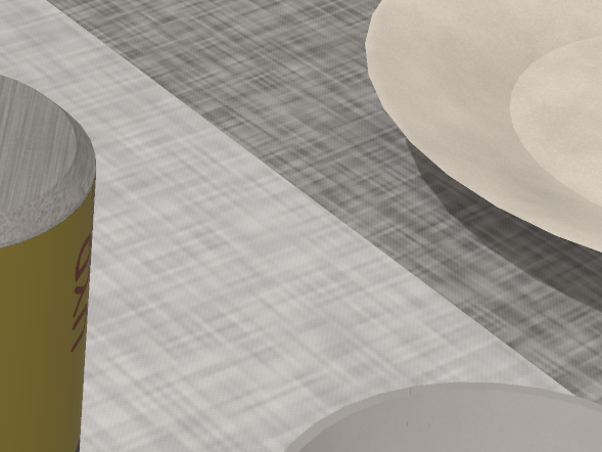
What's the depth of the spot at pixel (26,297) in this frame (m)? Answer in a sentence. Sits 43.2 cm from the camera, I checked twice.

Along the camera's viewing axis, the spot at pixel (26,297) is 0.432 metres out.

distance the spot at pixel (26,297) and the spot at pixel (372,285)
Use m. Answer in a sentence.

The Euclidean distance from the spot at pixel (26,297) to the spot at pixel (372,285) measures 0.21 metres.

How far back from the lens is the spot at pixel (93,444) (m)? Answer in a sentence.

Along the camera's viewing axis, the spot at pixel (93,444) is 0.561 metres out.

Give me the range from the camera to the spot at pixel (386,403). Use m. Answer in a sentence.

The spot at pixel (386,403) has a depth from the camera of 0.546 metres.

